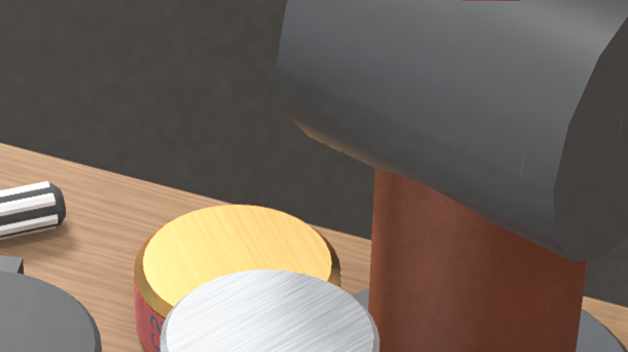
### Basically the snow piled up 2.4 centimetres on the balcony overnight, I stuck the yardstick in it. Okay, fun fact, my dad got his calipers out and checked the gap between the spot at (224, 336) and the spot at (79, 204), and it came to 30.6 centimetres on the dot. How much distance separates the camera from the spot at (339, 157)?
approx. 136.4 centimetres

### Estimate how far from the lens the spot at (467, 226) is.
approx. 74.8 centimetres

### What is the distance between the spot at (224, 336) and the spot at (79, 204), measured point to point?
30.6 centimetres

